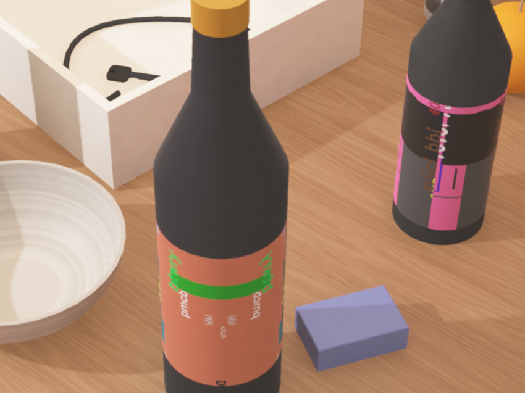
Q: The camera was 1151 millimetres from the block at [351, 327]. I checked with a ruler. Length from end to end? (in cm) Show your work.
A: Distance = 115.1 cm, as given
Opposite edges: (301, 340), (401, 314)
Size in pixels = √((401 − 301)² + (340 − 314)²) = 103 px
Focal length ≈ 1340 px
True size = distance × size in pixels ÷ focal length = 115.1 × 103 ÷ 1340 = 8.8 cm
